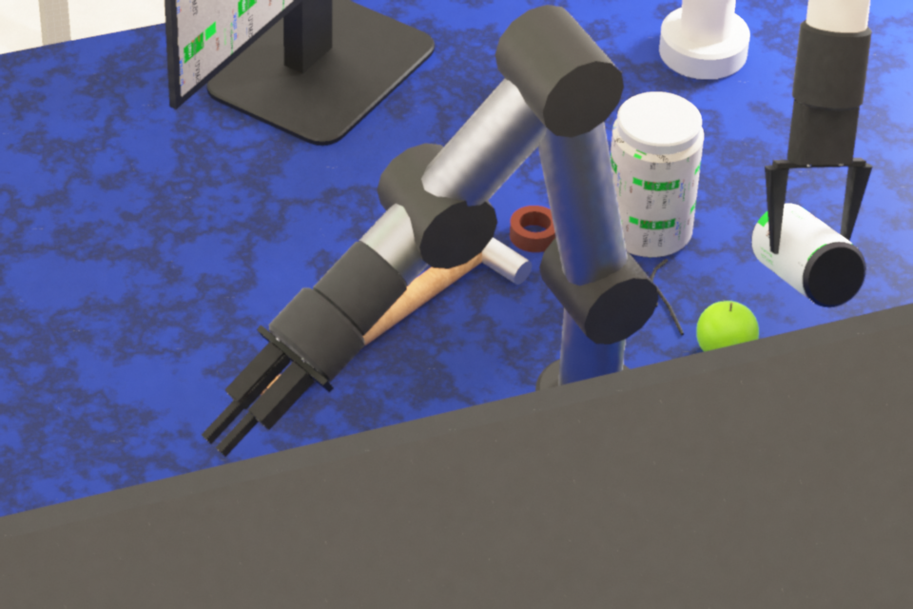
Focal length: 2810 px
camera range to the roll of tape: 282 cm
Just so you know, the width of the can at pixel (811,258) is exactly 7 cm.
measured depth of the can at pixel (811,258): 281 cm
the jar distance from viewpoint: 294 cm
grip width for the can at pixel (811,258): 7 cm
